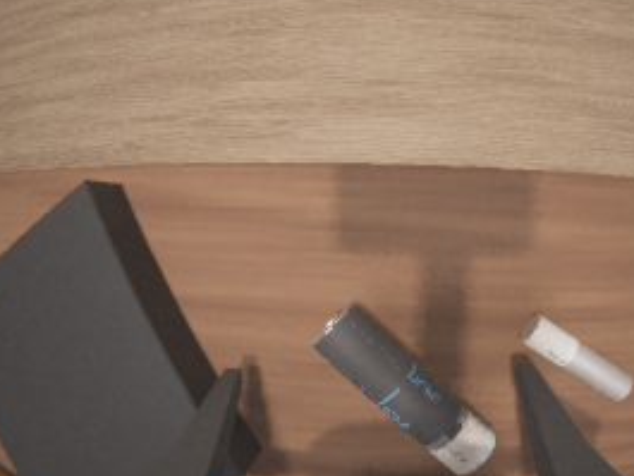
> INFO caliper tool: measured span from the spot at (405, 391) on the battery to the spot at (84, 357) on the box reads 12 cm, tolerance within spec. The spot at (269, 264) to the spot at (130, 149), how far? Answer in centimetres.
roughly 87 cm
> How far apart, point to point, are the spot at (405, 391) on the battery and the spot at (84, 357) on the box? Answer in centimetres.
12 cm
